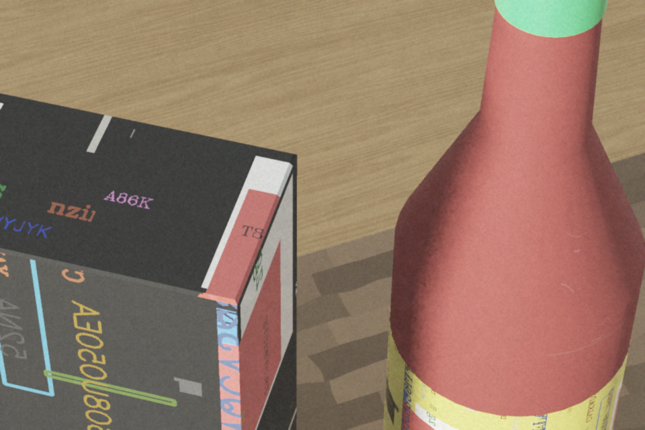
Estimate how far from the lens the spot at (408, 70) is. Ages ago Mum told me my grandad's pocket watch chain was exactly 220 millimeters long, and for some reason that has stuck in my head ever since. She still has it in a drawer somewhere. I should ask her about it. The spot at (408, 70) sits 2301 millimeters from the camera.
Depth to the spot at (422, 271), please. The spot at (422, 271) sits 589 millimeters from the camera.
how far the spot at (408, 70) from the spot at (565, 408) Measured point to point, the spot at (408, 70) and the spot at (565, 408) are 1707 millimeters apart.
